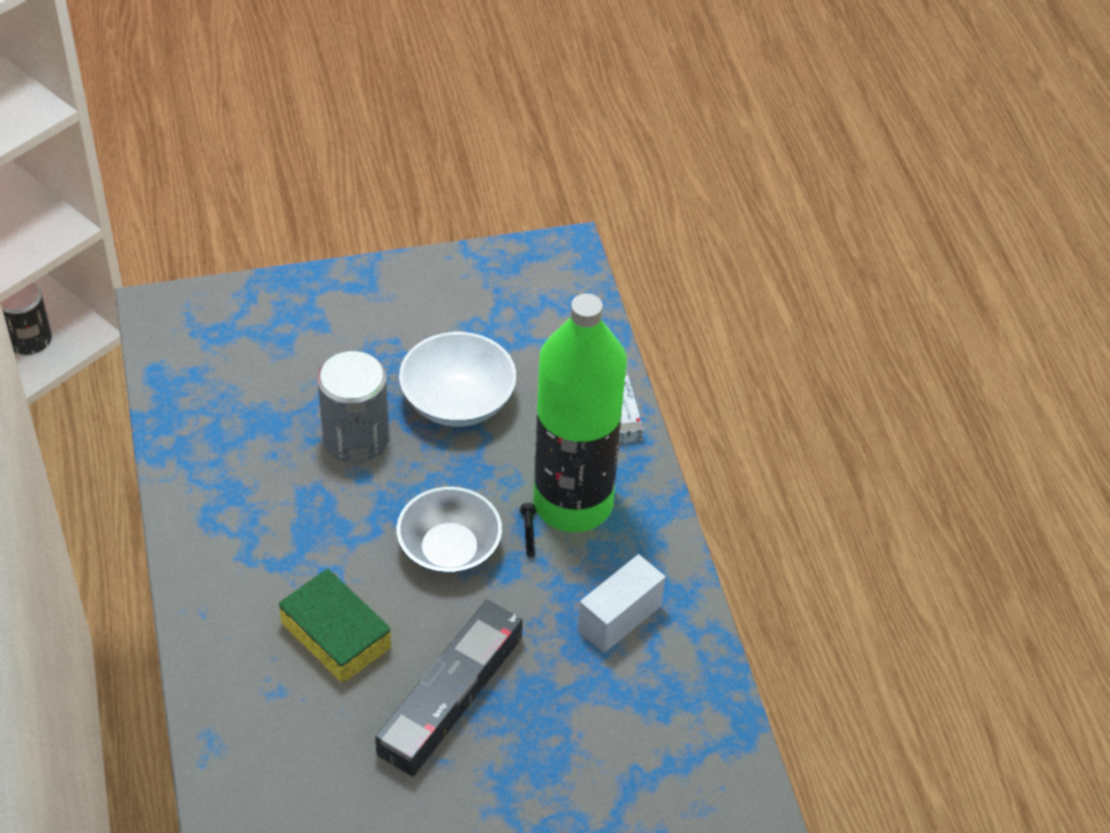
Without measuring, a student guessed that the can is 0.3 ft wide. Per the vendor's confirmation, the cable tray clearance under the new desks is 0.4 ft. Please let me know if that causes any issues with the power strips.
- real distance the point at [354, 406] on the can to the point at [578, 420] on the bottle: 0.9 ft
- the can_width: 0.2 ft
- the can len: 0.4 ft
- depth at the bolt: 6.8 ft
